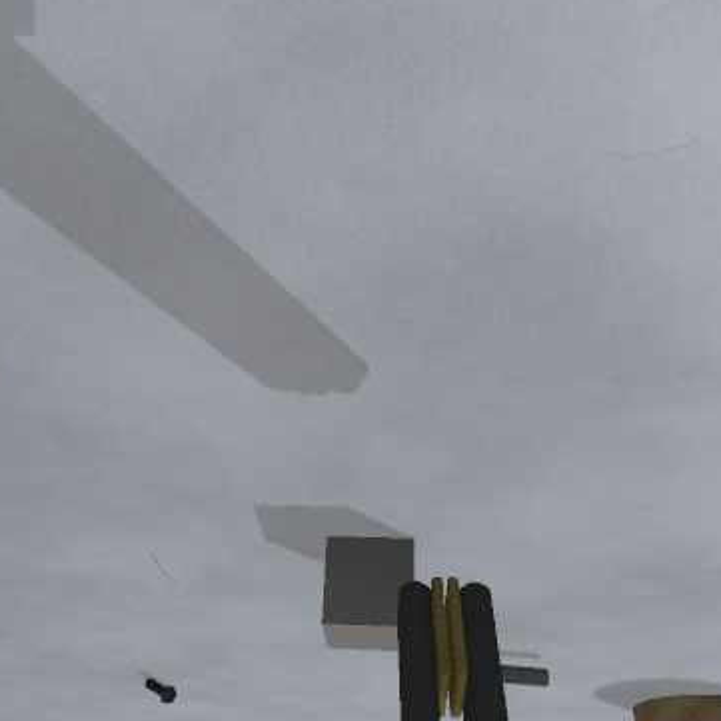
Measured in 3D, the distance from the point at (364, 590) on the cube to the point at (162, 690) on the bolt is 184 mm.
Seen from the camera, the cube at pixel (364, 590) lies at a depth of 188 mm.
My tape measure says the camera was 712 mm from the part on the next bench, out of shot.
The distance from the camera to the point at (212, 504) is 183 mm.
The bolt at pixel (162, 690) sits 332 mm from the camera.
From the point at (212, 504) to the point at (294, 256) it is 88 mm.
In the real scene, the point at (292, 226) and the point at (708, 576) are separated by 155 mm, point to point.
